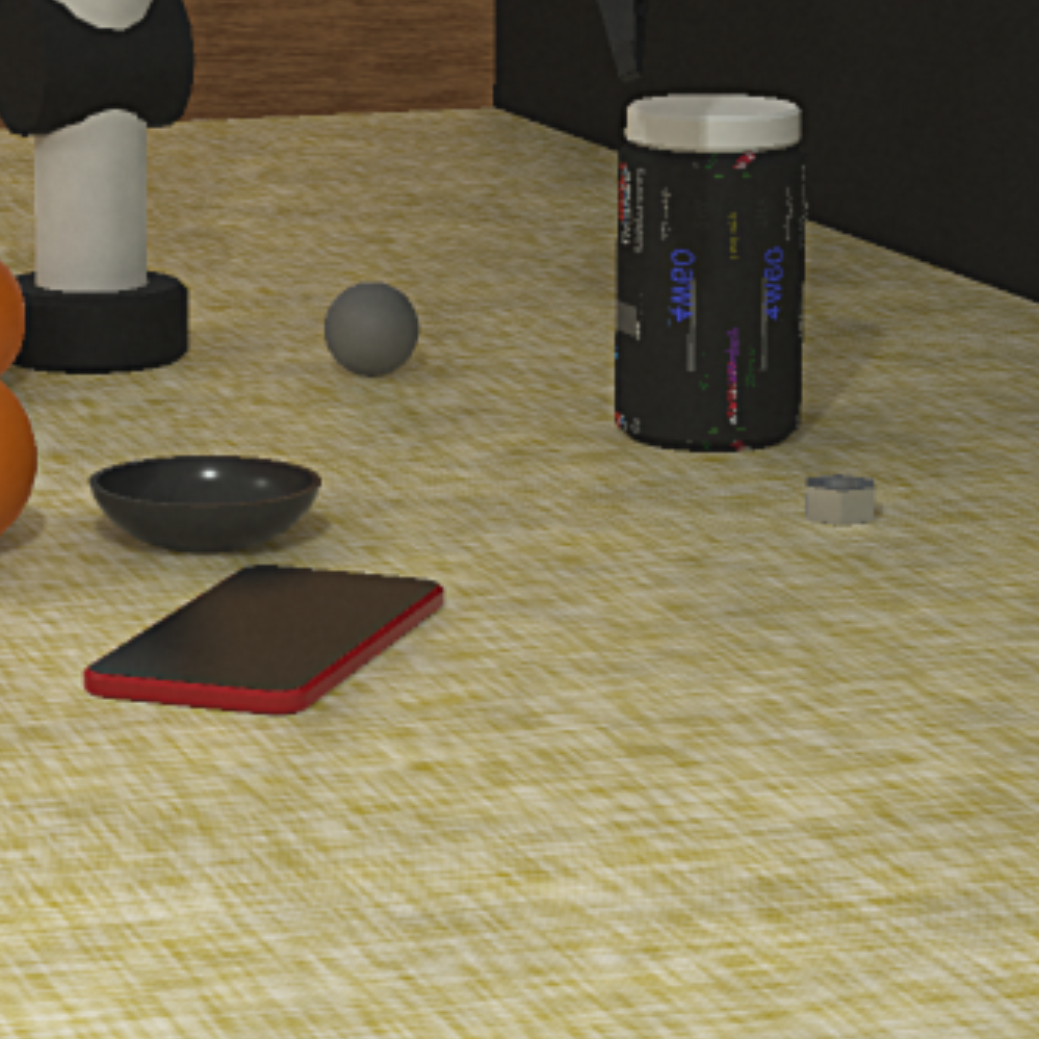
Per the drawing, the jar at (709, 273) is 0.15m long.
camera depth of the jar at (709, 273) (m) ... 1.73
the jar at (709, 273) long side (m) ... 0.15
